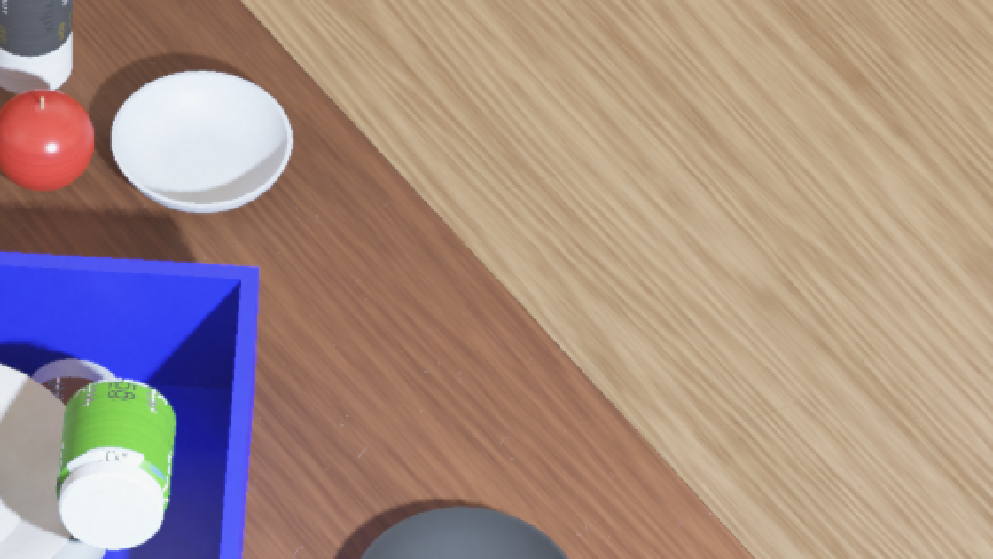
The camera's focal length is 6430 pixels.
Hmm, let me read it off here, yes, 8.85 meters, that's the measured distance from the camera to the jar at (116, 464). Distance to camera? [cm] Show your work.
Distance from the camera = 885.0 cm (your figure)
So the depth is 885.0 cm.
